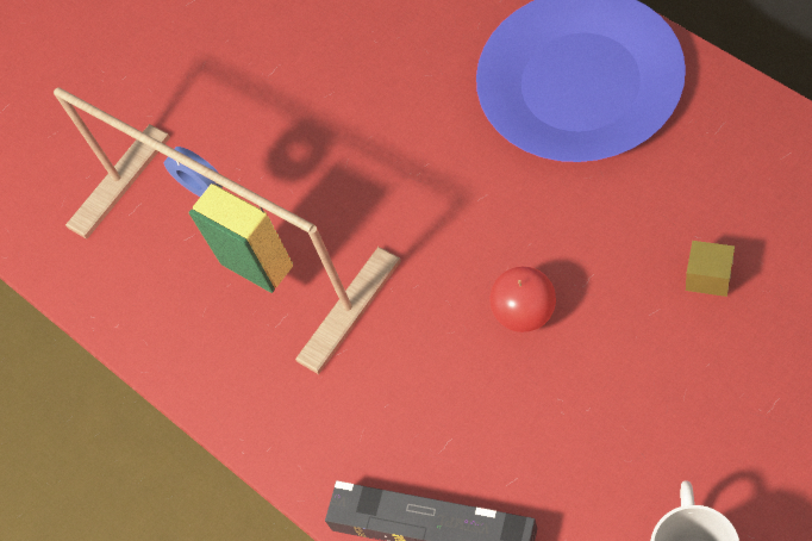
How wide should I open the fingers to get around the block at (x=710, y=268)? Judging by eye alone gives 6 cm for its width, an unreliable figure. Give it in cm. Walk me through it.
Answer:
Depth ≈ 139.4 cm
Endpoints: (689, 265), (730, 271)
Apparent span = √((730 − 689)² + (271 − 265)²) = 41 px
Focal length ≈ 1330 px
Actual span = depth × apparent span ÷ focal length = 139.4 × 41 ÷ 1330 = 4.3 cm
